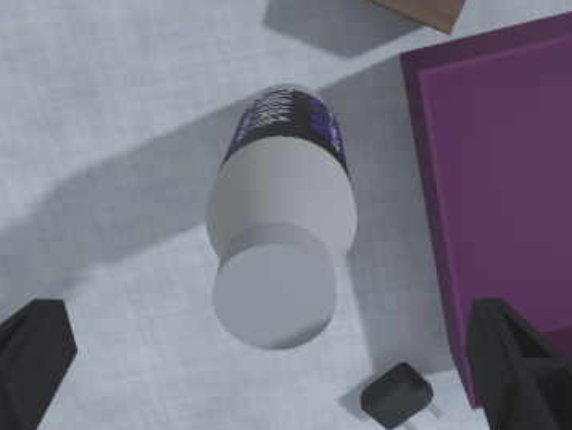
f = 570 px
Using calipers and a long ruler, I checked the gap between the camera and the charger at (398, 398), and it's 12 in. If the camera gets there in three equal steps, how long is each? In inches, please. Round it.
4 in.
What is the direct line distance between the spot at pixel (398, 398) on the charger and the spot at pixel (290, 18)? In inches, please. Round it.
~8 in.
